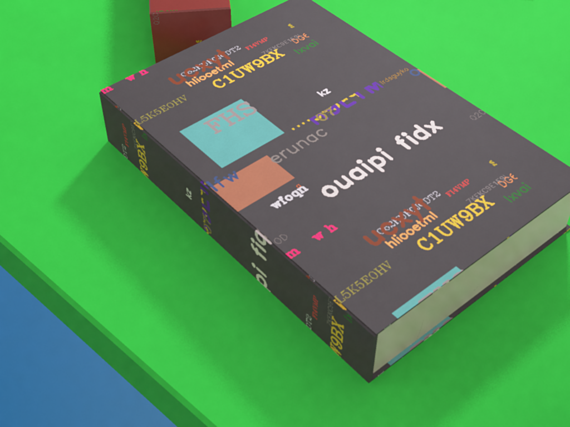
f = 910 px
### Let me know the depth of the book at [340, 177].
42.7 cm

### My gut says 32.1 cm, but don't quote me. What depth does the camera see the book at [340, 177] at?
42.7 cm

